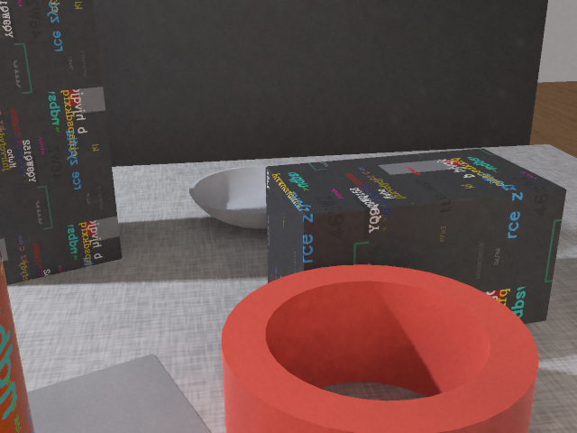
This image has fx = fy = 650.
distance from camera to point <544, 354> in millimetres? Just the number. 296
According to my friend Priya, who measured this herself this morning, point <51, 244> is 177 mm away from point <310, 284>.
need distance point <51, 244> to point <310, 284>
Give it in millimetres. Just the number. 177
